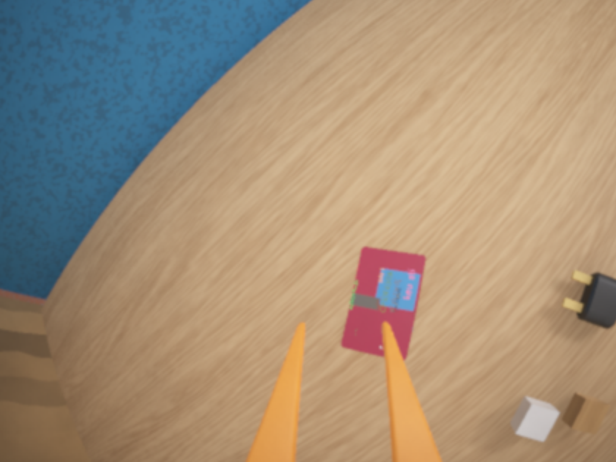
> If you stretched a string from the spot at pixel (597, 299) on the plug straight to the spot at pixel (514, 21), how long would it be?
about 11.7 inches
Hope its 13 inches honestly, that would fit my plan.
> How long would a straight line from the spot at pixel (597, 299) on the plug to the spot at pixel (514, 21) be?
about 11.7 inches
